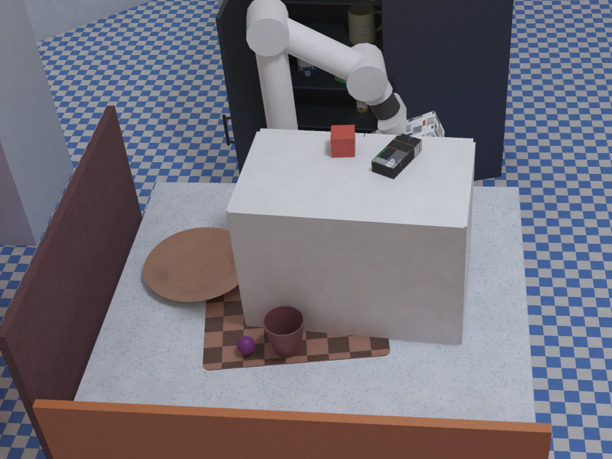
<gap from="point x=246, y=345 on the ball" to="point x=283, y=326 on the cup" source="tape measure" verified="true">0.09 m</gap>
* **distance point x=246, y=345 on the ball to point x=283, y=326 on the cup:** 0.09 m
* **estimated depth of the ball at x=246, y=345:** 1.92 m
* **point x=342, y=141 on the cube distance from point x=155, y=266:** 0.55 m
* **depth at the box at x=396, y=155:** 1.85 m
